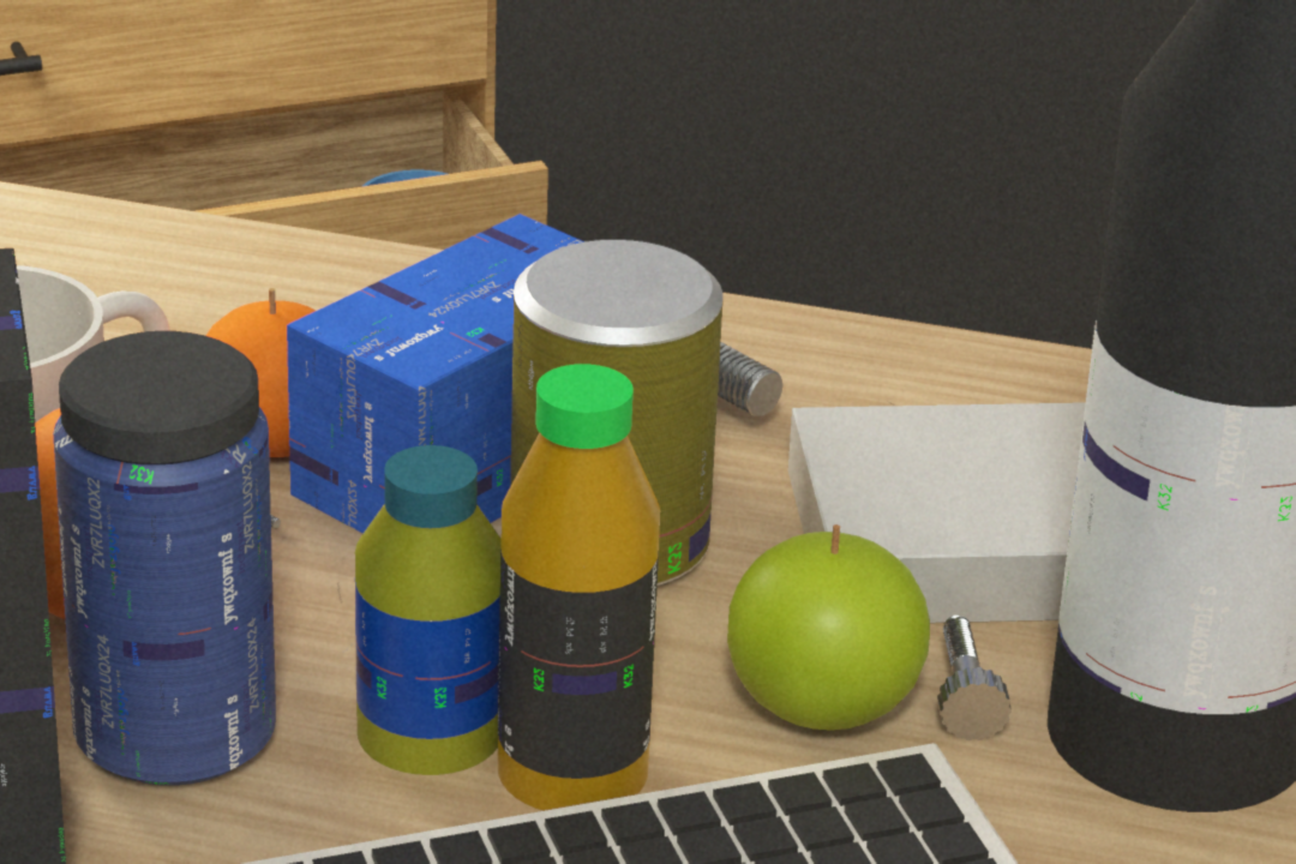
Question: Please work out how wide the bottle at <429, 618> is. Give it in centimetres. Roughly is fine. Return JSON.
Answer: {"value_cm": 5}

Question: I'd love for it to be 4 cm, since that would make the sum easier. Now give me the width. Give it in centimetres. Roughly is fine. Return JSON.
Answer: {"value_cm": 5}

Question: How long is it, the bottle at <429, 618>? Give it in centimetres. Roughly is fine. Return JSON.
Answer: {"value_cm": 11}

